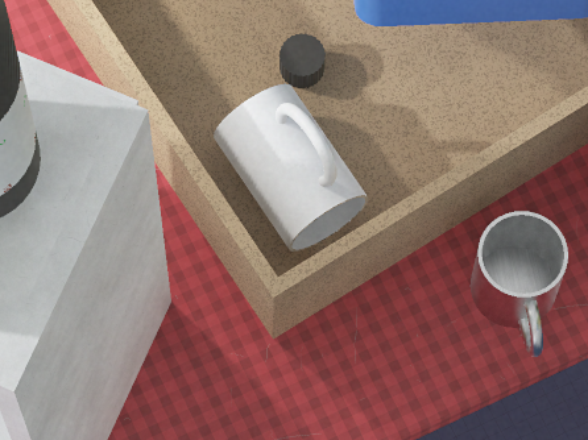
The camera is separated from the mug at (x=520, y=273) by 2.3 m.
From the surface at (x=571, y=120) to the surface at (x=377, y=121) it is 0.2 m.
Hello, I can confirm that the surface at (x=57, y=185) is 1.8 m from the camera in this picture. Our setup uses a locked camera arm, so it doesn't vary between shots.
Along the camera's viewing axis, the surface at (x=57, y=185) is 1.8 m out.
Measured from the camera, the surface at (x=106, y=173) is 1.8 m away.
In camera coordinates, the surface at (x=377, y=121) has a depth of 2.3 m.
